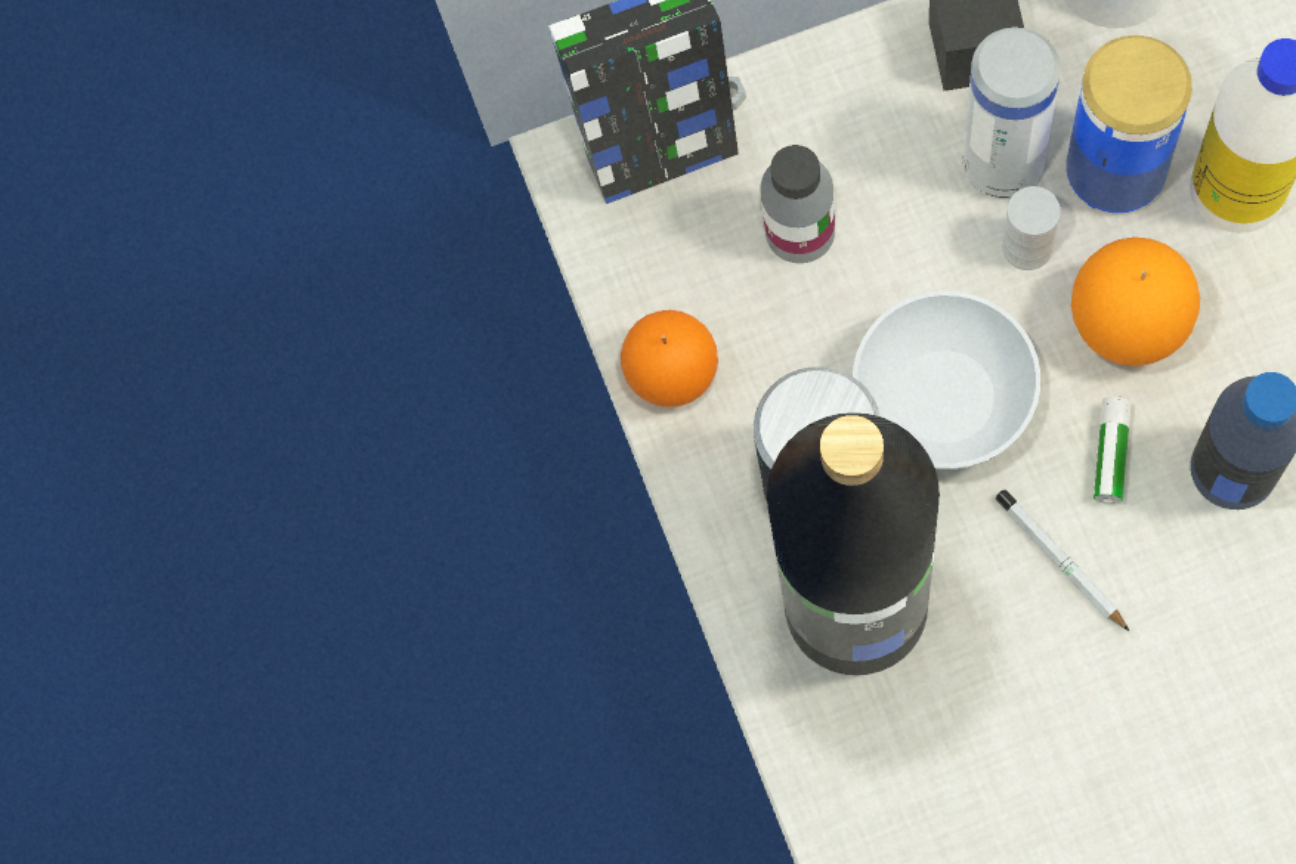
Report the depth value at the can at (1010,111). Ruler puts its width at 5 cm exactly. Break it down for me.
Physical span = 5.0 cm, as given
Edges: (968, 109), (1051, 116)
Span in pixels = √((1051 - 968)² + (116 - 109)²) = 83 px
Focal length ≈ 2110 px
Distance = focal length · physical span / span in pixels = 2110 · 5.0 / 83 = 127.1 cm
